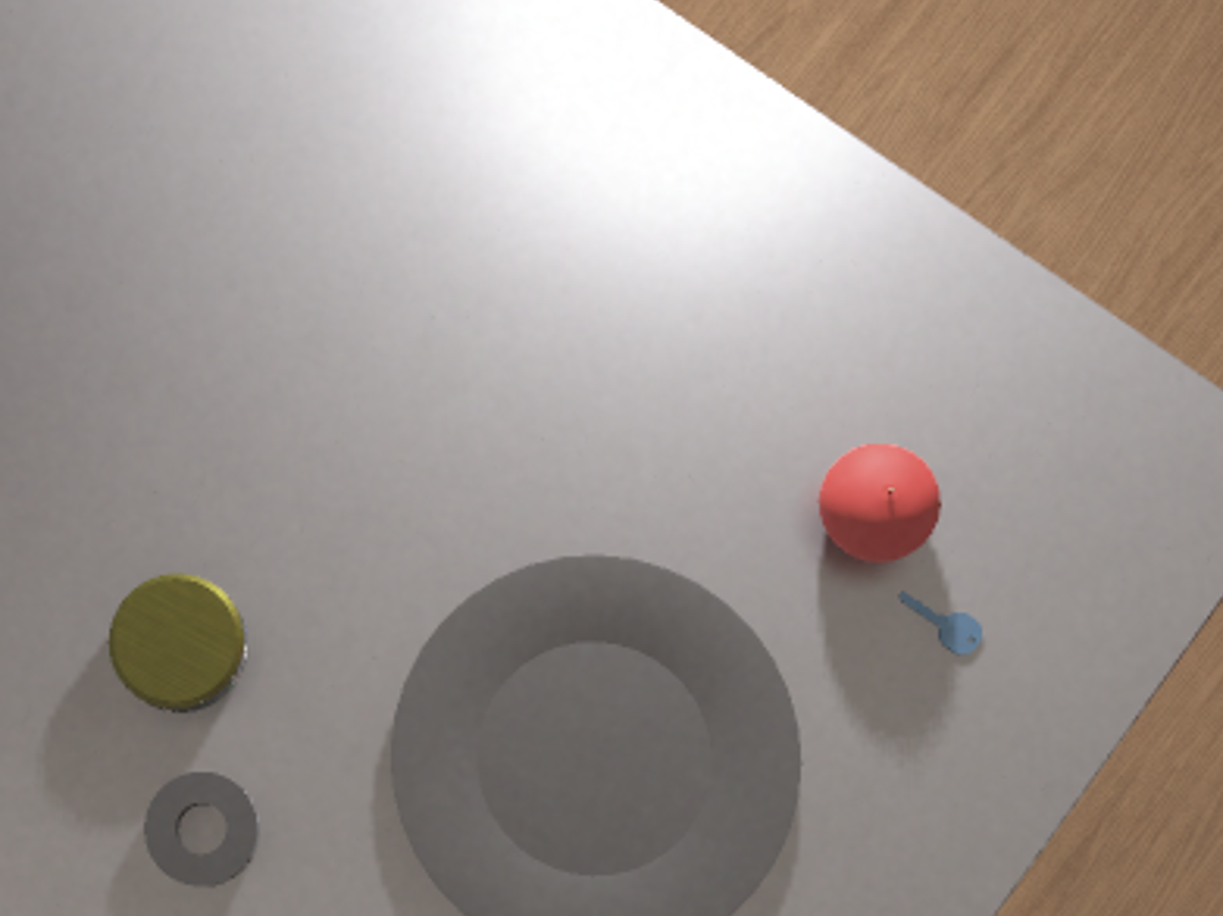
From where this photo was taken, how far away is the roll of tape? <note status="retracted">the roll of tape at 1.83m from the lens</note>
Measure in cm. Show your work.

True span ~ 7.0 cm
Endpoints: (145, 830), (258, 830)
Apparent span = 258 - 145 = 113 px
Focal length ~ 2300 px
Depth = focal length * true span / apparent span = 2300 * 7.0 / 113 = 142.5 cm
